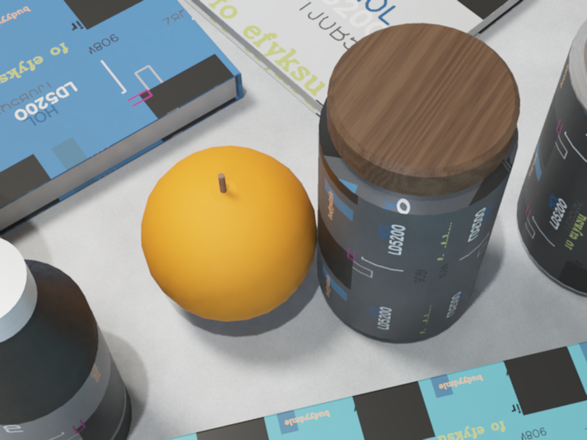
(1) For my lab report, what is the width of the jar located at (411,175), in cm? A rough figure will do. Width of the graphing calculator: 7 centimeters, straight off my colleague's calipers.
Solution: 6 centimeters
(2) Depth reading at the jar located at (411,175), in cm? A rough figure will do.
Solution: 30 centimeters
